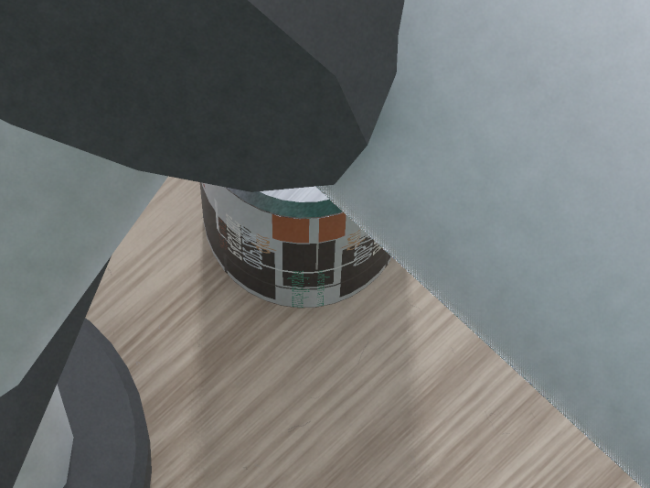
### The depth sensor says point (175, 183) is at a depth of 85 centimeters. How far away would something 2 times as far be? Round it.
170 centimeters

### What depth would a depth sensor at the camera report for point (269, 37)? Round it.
29 centimeters

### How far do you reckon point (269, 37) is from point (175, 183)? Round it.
56 centimeters

